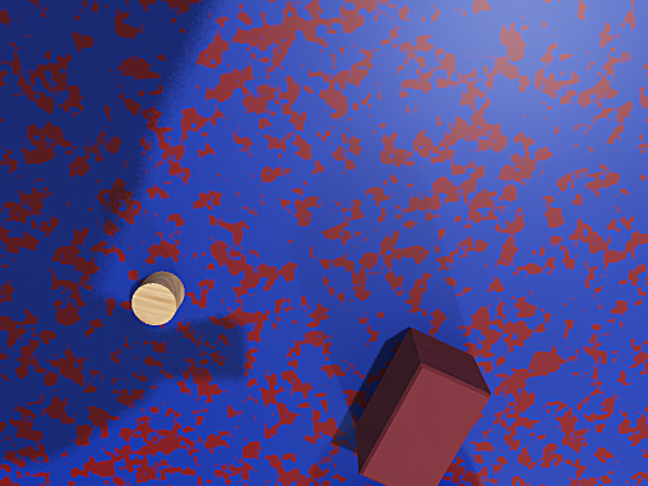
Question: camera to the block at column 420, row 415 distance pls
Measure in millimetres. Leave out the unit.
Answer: 344

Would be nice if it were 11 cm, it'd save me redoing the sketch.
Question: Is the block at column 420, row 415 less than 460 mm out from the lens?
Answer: Yes

